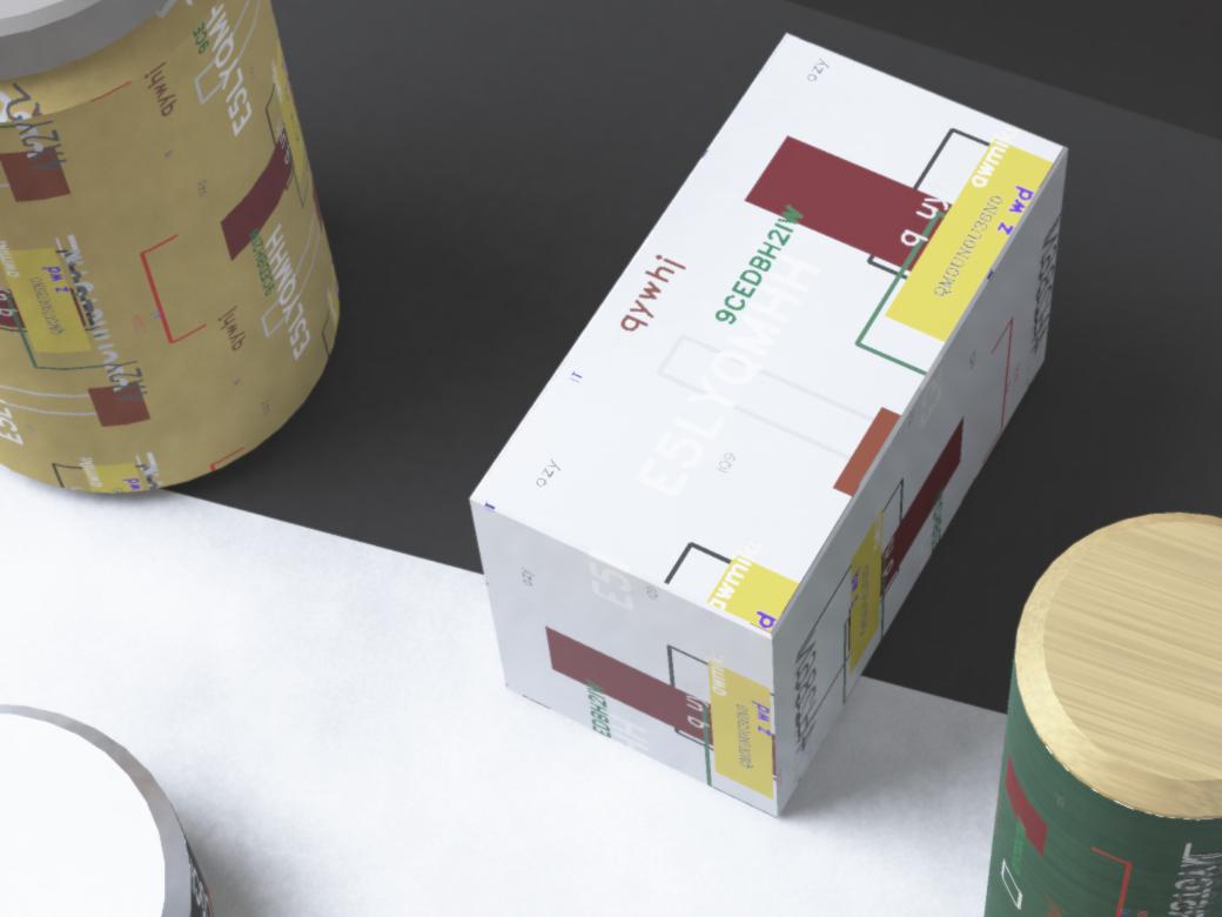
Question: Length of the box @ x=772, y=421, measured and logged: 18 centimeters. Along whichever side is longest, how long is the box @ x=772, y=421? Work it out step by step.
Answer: Physical size = 18.0 cm (your figure)
So the length is 18.0 cm.
